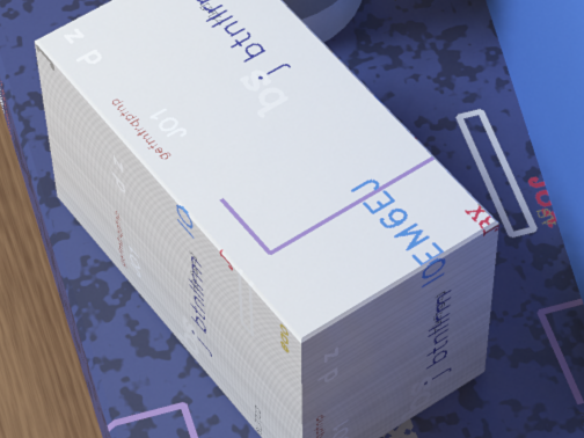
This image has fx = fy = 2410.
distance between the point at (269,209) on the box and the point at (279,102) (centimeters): 3.6
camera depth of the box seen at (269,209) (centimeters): 61.8
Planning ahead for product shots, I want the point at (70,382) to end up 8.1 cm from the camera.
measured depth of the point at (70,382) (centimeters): 178.3
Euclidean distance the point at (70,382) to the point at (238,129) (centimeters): 116.7
